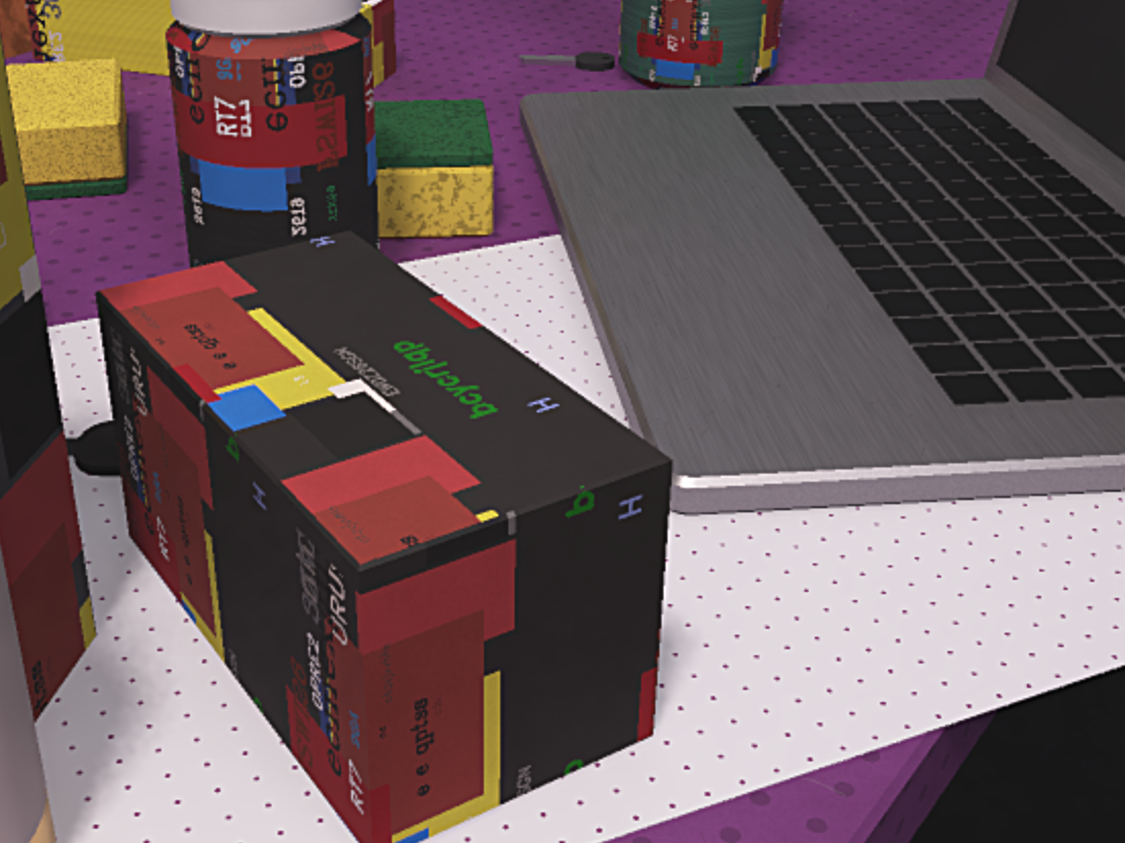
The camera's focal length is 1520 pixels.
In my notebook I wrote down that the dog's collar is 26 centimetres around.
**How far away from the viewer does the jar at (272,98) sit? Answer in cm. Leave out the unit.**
46.2

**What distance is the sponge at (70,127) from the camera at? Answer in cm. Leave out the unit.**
59.3

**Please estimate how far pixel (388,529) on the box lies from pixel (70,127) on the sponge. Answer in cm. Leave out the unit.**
37.3

